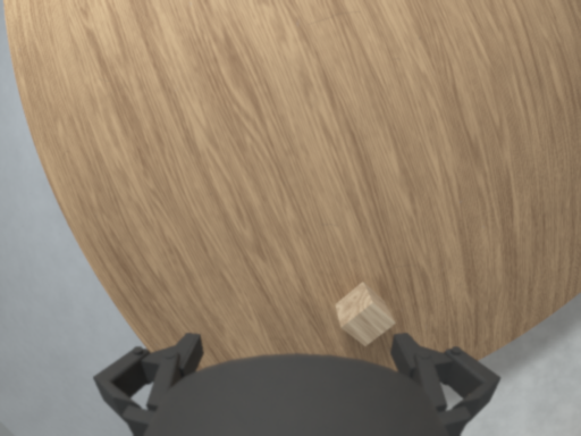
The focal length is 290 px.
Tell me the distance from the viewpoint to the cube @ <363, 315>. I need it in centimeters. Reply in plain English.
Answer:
The camera depth at the cube @ <363, 315> is 23.9 cm.
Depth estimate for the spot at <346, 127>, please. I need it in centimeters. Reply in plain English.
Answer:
The distance from the camera to the spot at <346, 127> is 22.6 cm.
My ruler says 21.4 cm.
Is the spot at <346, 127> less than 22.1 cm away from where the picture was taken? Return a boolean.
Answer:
true
